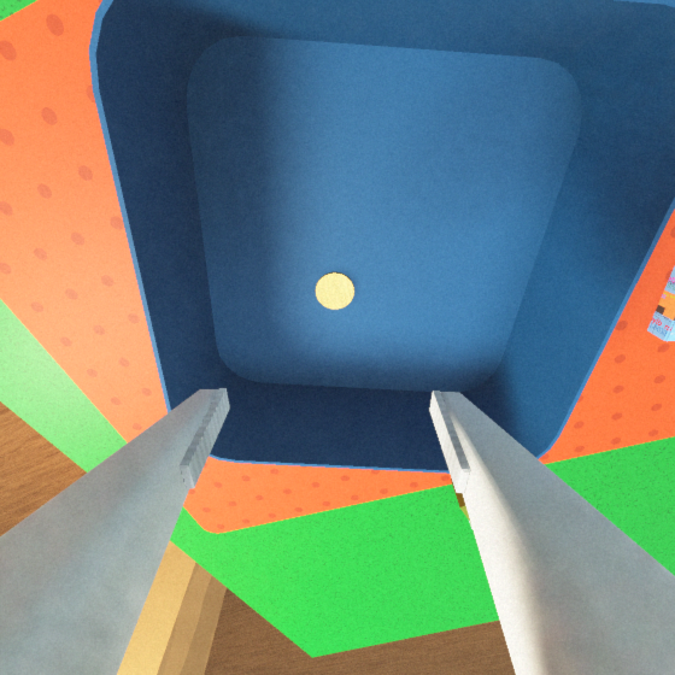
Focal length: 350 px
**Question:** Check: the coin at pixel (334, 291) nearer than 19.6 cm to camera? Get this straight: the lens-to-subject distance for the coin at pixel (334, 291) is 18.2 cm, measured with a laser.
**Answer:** yes

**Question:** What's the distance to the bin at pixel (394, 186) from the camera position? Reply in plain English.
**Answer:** The bin at pixel (394, 186) is at a depth of 15.9 cm.

